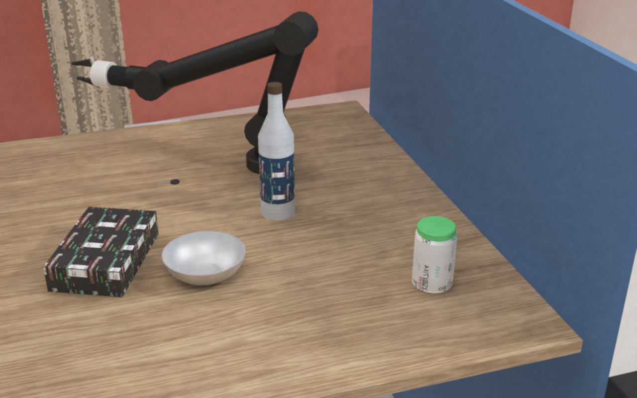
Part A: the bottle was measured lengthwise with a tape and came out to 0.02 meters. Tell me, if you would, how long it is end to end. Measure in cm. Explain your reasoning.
0.02 meters can't be right, so I'll go by the picture.
Depth: about 176.1 cm
Edge pixels: (275, 82), (277, 220)
Size in the image = sqrt((277 - 275)^2 + (220 - 82)^2) = 138 px
Focal length: about 830 px
Real size = depth * size in the image / focal length = 176.1 * 138 / 830 = 29.3 cm
